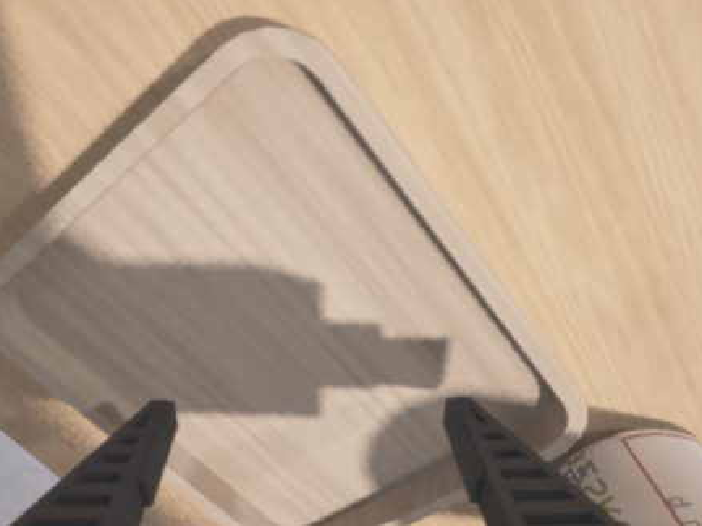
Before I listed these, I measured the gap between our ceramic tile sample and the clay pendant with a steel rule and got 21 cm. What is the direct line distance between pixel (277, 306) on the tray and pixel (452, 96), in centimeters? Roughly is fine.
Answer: About 7 cm
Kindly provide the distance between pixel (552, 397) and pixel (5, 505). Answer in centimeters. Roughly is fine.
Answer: About 173 cm
